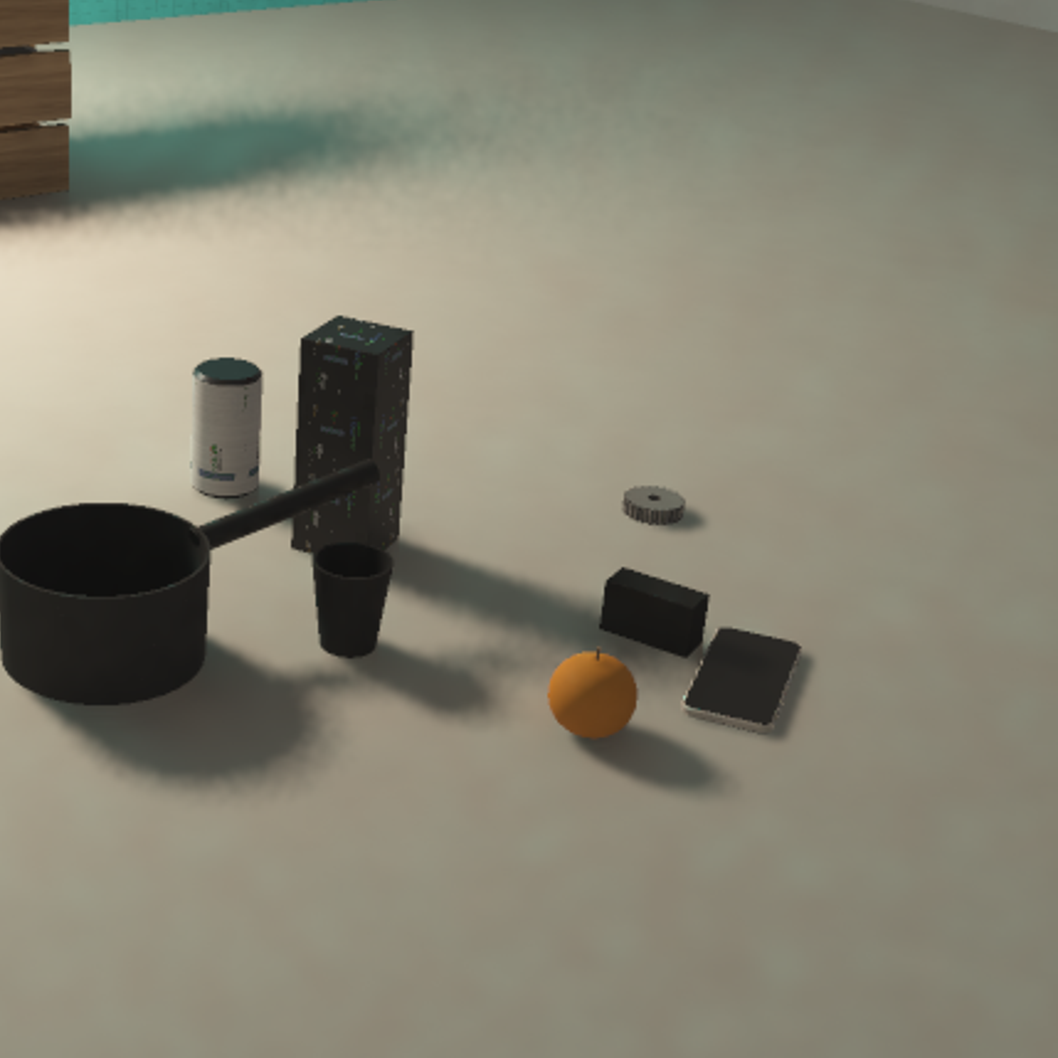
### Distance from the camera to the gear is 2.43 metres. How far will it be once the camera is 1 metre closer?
It works out to 1.43 metres.

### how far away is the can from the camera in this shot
2.39 metres from the camera.

